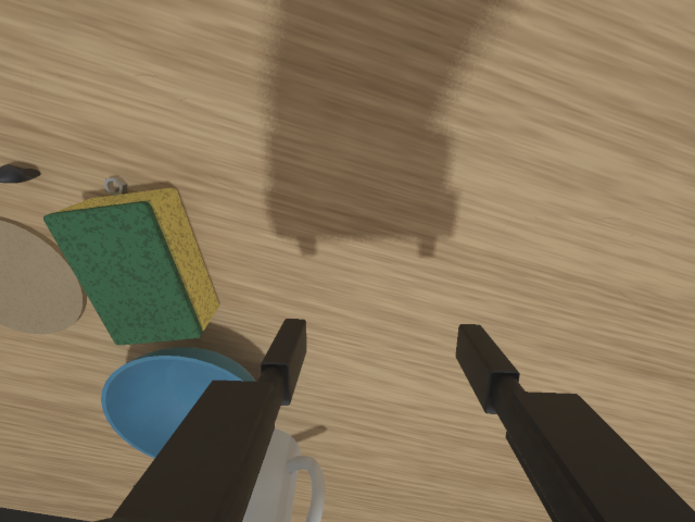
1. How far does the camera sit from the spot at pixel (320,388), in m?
0.263 m
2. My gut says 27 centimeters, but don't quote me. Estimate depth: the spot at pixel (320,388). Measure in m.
0.263 m
